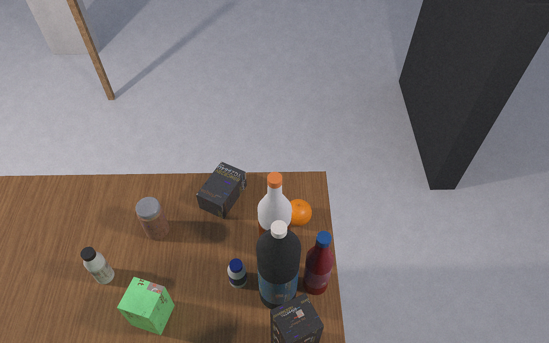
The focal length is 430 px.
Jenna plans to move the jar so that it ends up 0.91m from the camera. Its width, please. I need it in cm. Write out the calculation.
Distance ≈ 102.7 cm
Edge pixels: (141, 223), (164, 212)
Span in the image = sqrt((164 - 141)^2 + (223 - 212)^2) = 25 px
Physical span = distance * span in the image / focal length = 102.7 * 25 / 430 = 6.0 cm
